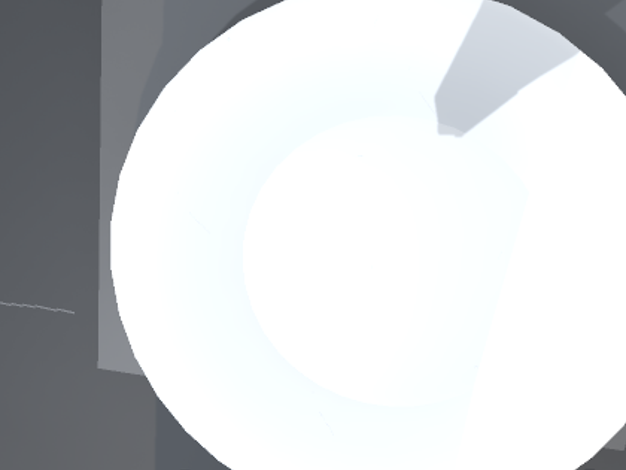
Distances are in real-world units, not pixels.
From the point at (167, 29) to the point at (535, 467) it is 8.1 inches.
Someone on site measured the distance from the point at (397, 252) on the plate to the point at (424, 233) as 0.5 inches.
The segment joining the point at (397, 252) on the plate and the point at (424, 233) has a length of 0.5 inches.
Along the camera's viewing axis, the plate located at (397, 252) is 10.1 inches out.
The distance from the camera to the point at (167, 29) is 10 inches.
